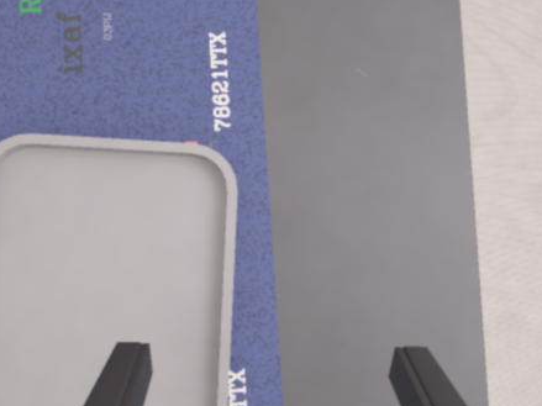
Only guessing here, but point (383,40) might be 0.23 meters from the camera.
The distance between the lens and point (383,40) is 0.29 meters.
